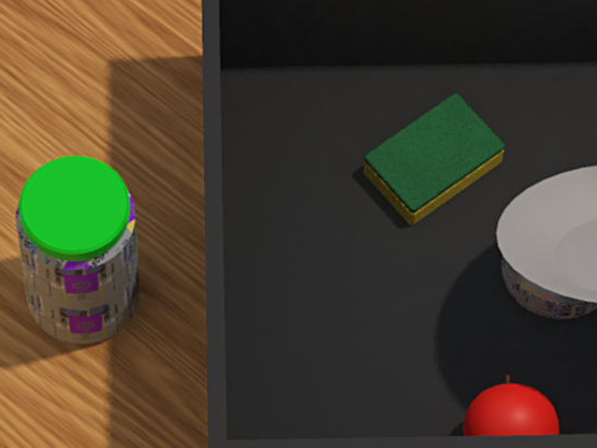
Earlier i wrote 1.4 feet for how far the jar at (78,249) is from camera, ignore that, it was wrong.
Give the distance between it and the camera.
The depth is 6.7 feet.

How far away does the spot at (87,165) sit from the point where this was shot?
6.8 feet from the camera.

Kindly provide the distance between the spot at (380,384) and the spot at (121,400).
It's about 0.6 feet.

